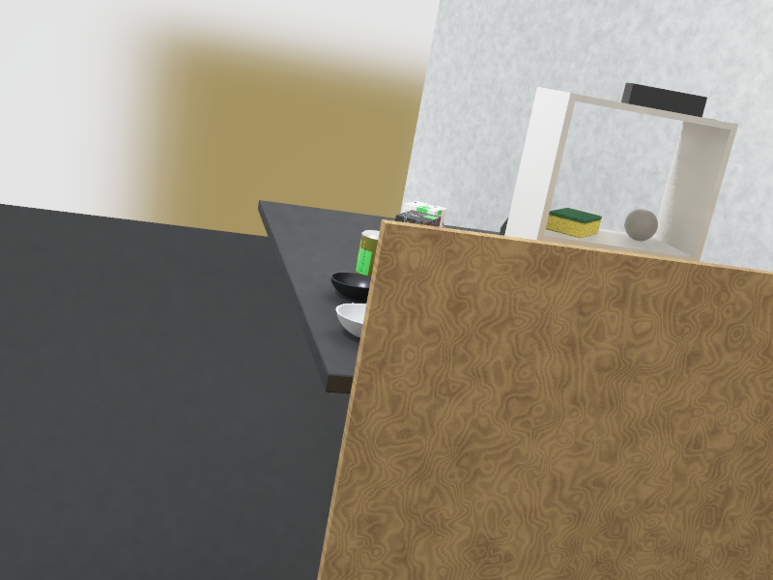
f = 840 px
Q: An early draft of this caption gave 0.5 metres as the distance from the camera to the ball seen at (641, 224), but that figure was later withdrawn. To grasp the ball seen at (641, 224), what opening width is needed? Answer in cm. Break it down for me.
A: Distance from the camera ~ 144.5 cm
Opposite edges: (624, 224), (657, 224)
Size in the image = 657 - 624 = 33 px
Physical size = distance from the camera * size in the image / focal length = 144.5 * 33 / 840 = 5.7 cm
